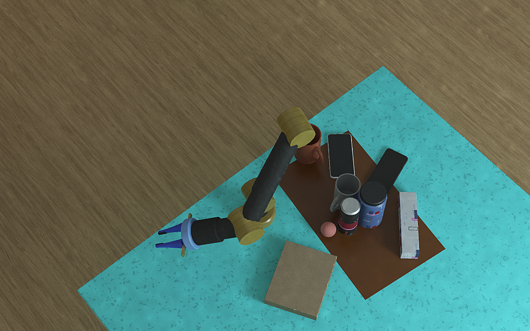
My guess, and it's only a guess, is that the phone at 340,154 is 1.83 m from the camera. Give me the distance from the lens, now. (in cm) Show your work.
True size ~ 7.1 cm
Edge pixels: (328, 156), (352, 154)
Apparent size = sqrt((352 - 328)**2 + (156 - 154)**2) = 24 px
Focal length ~ 890 px
Depth = focal length * true size / apparent size = 890 * 7.1 / 24 = 263.3 cm
